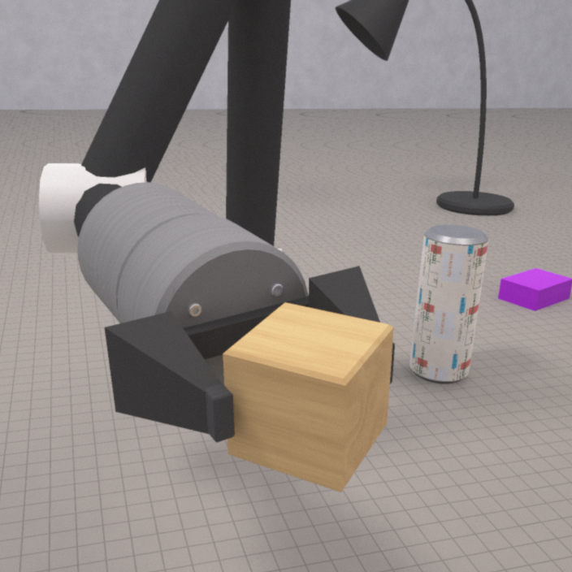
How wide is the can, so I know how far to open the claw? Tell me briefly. Maybe 5.2 centimetres.
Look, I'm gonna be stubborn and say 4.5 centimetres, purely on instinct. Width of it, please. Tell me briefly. Roughly 5.2 centimetres.
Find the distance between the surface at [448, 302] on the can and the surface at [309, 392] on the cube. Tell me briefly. That's roughly 41.5 centimetres.
